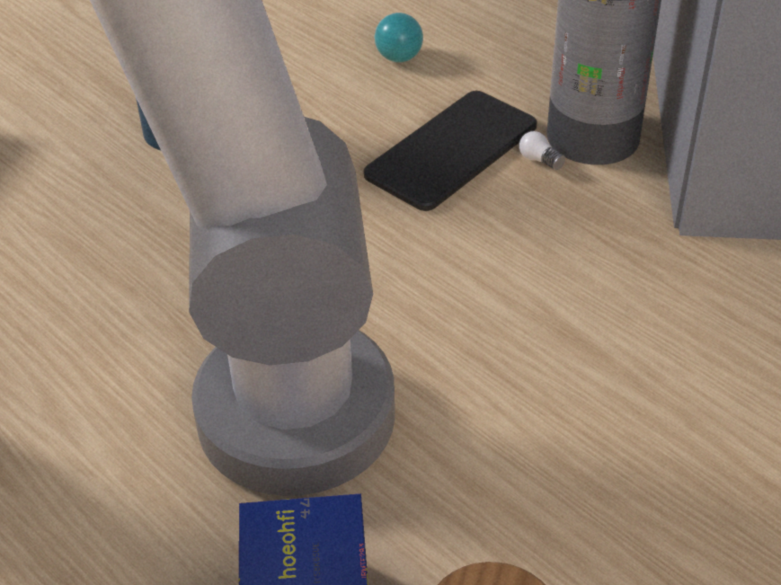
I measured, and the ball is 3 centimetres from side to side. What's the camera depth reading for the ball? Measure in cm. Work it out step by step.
Physical span = 3.0 cm (your figure)
Opposite edges: (375, 37), (422, 37)
Apparent span = 422 - 375 = 47 px
Focal length ≈ 1240 px
Distance from the camera = focal length · physical span / apparent span = 1240 · 3.0 / 47 = 79.1 cm
